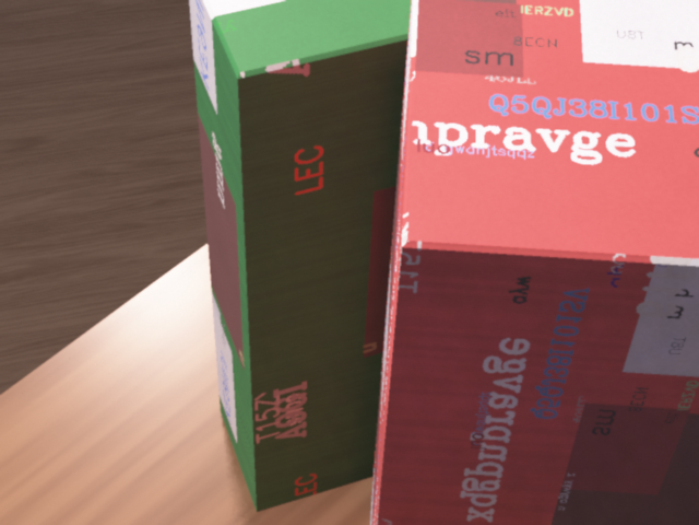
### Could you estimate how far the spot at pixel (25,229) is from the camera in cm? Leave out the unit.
209.3

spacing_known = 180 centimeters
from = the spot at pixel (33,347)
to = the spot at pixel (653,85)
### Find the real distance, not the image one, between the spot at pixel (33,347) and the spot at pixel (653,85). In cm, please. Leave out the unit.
180

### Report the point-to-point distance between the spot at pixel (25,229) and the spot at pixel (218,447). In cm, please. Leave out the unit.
171.6

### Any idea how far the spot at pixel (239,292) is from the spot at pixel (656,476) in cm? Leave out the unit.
12.2

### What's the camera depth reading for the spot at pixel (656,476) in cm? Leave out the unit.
27.8

